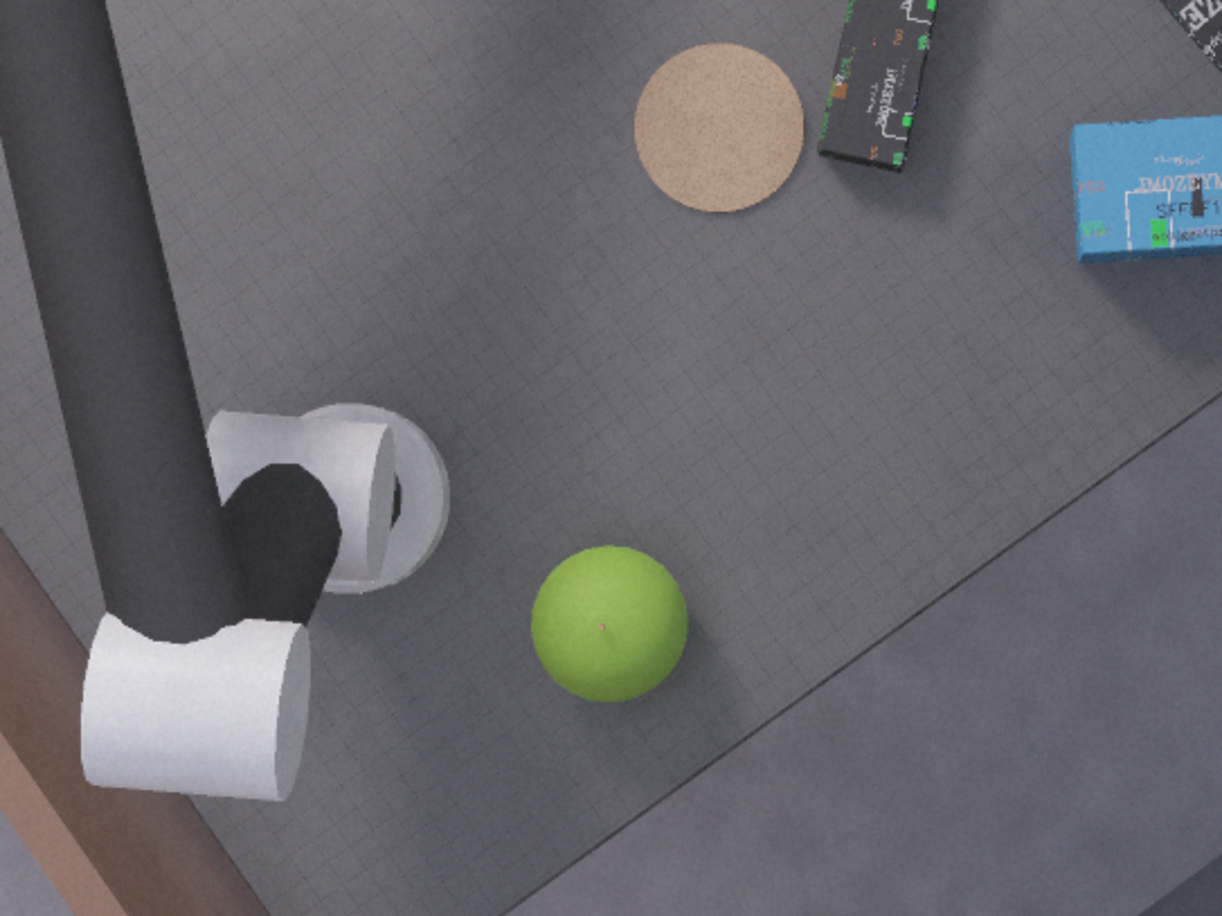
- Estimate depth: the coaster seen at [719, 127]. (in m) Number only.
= 1.89
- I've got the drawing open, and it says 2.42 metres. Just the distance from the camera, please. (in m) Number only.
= 2.42
